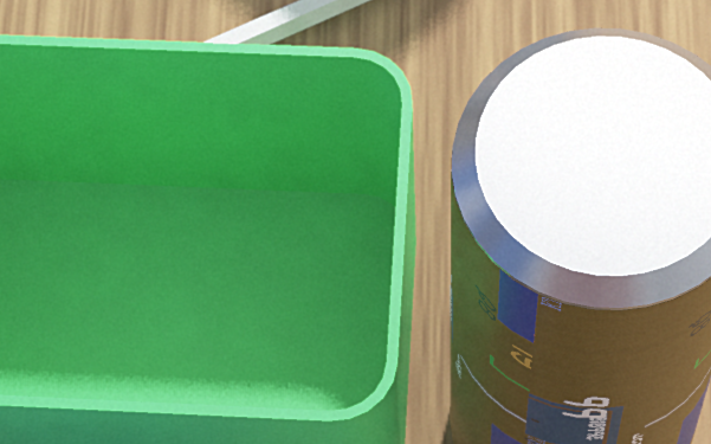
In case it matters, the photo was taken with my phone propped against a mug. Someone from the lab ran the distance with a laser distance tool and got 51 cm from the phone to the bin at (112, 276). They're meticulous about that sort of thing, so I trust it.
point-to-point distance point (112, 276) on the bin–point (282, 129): 5.4 cm
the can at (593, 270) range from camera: 36.8 cm
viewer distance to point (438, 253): 51.3 cm
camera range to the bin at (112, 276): 51 cm
